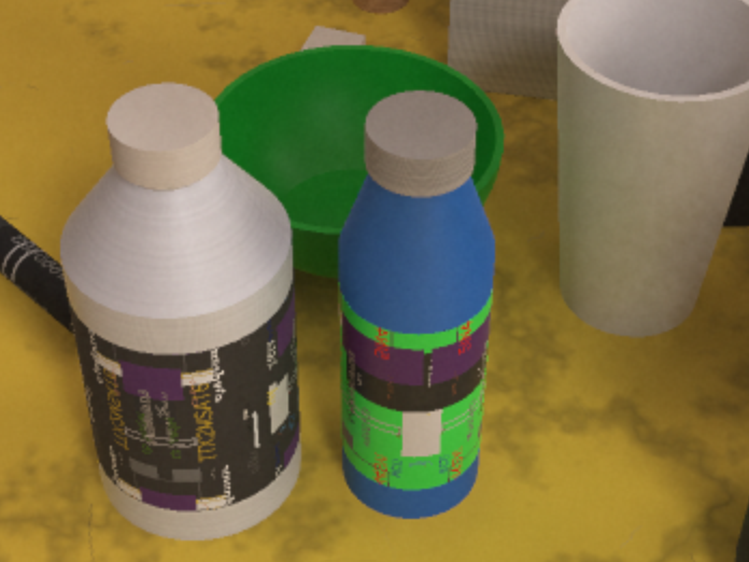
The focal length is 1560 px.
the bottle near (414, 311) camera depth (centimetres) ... 43.7
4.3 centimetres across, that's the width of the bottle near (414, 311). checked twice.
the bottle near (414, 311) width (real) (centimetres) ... 4.3
